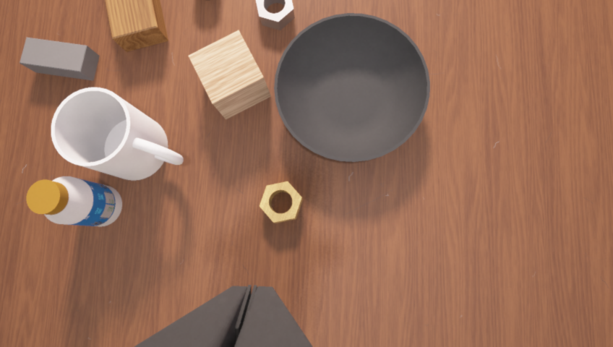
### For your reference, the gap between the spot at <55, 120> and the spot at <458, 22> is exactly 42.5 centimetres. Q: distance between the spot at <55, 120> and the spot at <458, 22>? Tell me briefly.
Straight line: 42.5 centimetres.

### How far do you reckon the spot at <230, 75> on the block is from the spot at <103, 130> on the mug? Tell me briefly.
I get 15.8 centimetres.

